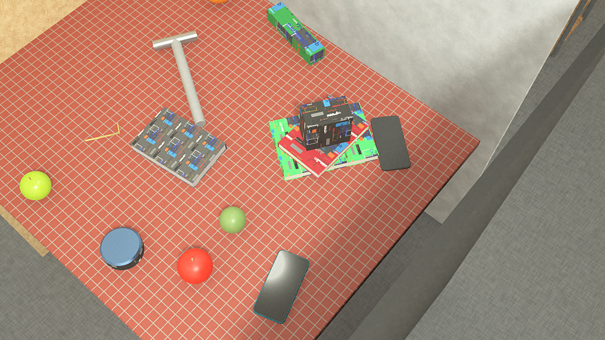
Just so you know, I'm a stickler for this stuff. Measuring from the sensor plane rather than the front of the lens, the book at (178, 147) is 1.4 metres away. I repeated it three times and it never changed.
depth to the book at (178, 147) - 1.4 metres
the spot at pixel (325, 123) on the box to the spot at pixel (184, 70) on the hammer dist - 0.41 metres
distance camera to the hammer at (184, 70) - 1.5 metres
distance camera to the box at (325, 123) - 1.31 metres
